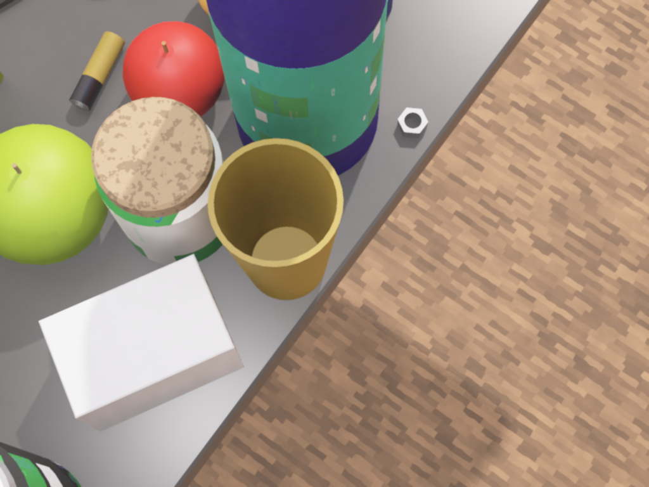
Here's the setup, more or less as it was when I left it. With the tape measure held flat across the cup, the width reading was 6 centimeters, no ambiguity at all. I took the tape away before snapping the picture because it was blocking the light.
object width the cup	6 centimeters.
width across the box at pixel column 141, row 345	8 centimeters.
